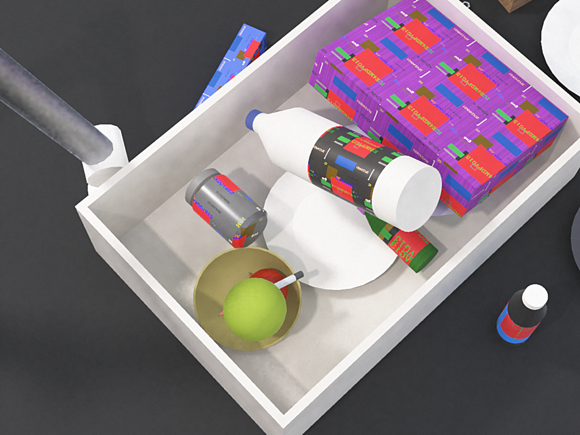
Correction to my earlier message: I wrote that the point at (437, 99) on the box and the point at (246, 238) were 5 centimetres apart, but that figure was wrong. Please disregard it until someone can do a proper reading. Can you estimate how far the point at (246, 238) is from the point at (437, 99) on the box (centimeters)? about 32 centimetres
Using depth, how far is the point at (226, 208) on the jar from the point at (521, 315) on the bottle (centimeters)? about 41 centimetres
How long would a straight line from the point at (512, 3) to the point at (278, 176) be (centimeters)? about 47 centimetres
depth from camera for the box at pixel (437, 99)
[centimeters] about 147 centimetres
